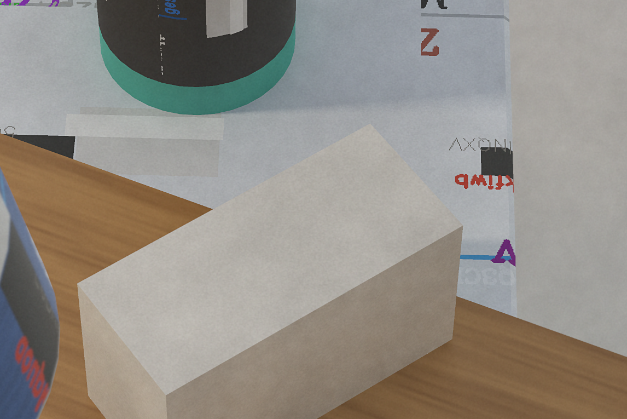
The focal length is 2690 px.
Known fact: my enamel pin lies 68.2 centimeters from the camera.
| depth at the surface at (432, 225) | 81.1 centimeters |
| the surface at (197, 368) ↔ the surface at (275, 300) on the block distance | 3.3 centimeters |
